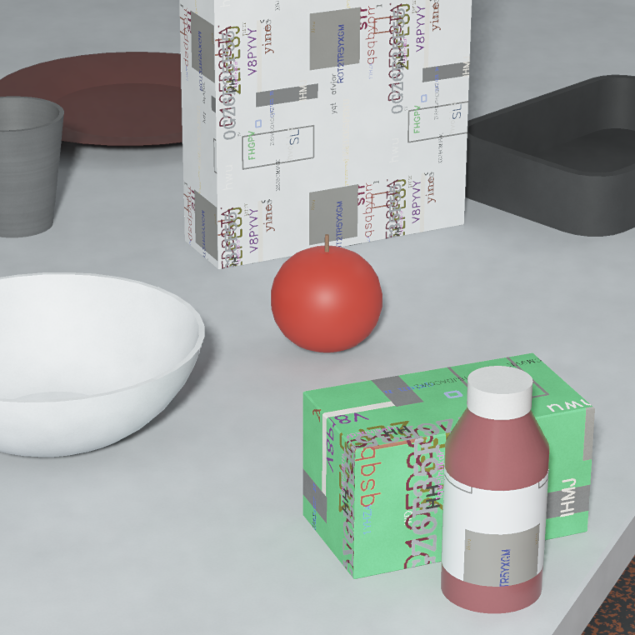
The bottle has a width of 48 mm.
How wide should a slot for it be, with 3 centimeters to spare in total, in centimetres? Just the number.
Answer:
7.8
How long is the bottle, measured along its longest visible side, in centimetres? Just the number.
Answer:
11.7
